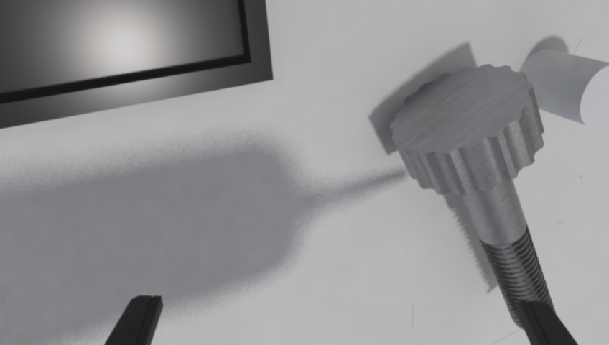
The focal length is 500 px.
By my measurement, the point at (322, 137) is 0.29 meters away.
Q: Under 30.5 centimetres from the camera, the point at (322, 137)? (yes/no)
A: yes
